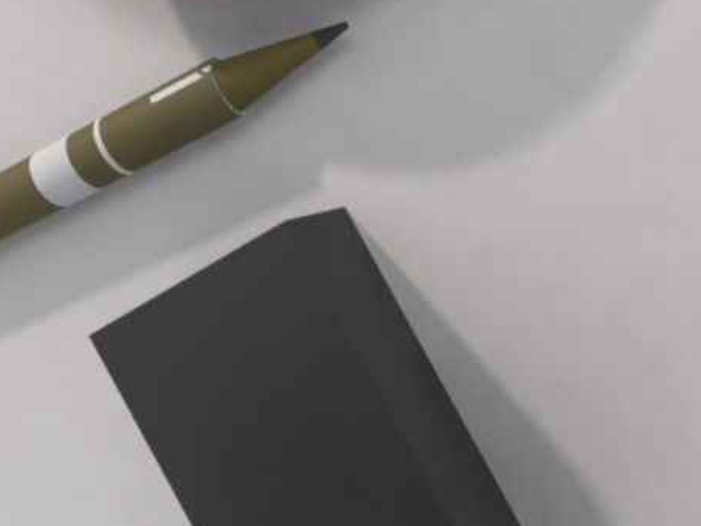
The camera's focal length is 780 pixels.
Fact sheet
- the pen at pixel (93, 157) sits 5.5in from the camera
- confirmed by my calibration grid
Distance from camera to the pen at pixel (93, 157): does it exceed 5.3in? Yes.
